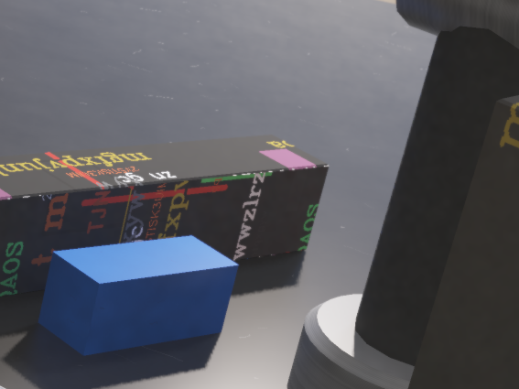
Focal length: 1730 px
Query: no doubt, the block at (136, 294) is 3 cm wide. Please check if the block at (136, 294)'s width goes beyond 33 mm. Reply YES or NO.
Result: NO
